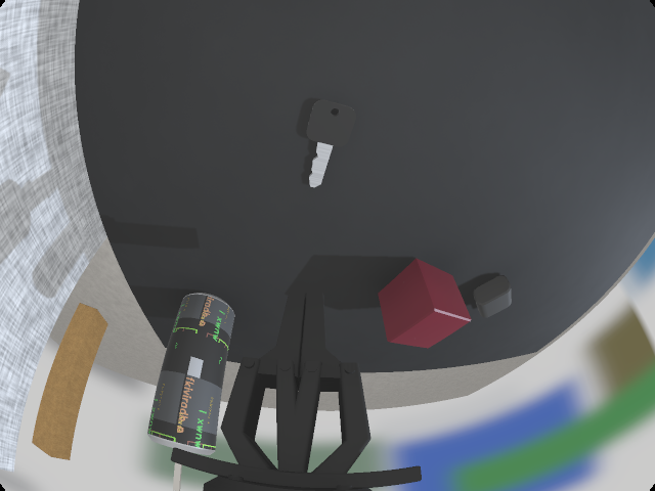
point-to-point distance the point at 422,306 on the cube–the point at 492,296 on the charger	0.1m.
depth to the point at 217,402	0.15m.
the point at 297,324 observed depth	0.11m.
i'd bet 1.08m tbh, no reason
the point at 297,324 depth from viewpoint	0.11m.
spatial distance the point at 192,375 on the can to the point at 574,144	0.33m.
